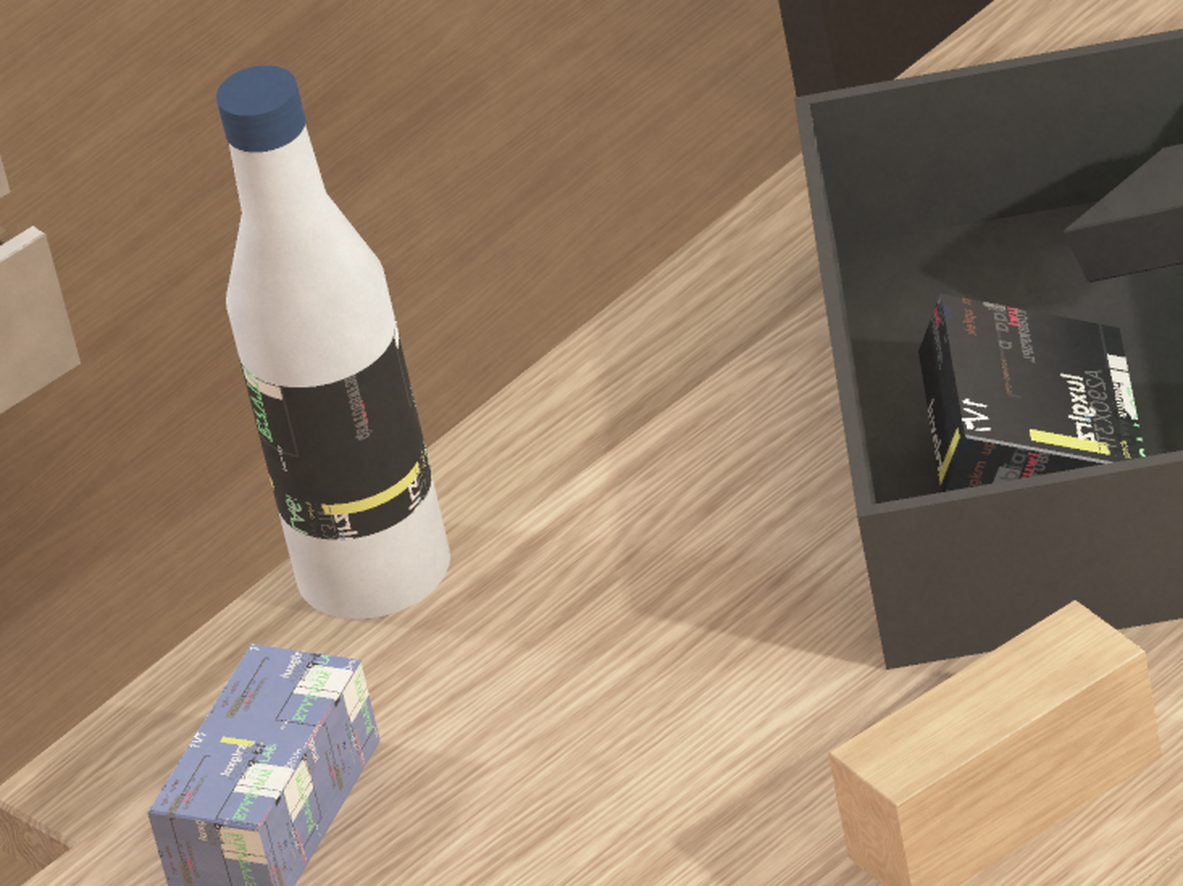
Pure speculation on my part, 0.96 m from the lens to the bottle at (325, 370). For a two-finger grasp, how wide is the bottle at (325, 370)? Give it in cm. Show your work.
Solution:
Depth ≈ 287.4 cm
Endpoints: (241, 360), (395, 322)
Span in the image = √((395 - 241)² + (360 - 322)²) = 159 px
Focal length ≈ 7730 px
Physical span = depth × span in the image / focal length = 287.4 × 159 / 7730 = 5.9 cm
